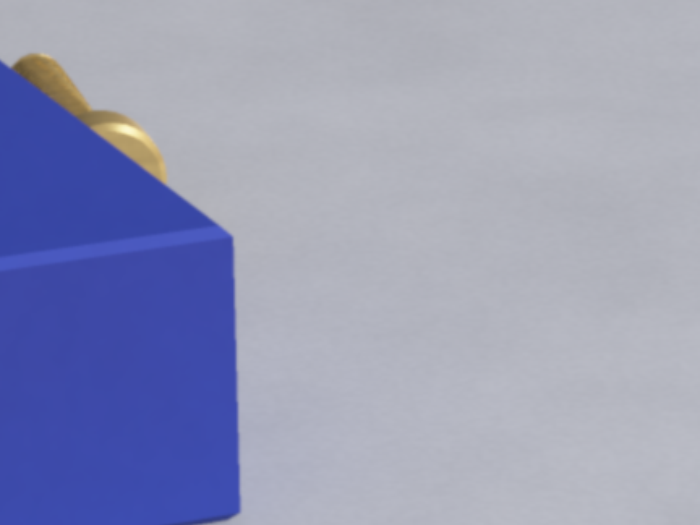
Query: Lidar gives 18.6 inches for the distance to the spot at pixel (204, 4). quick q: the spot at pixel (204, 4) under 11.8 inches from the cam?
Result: no
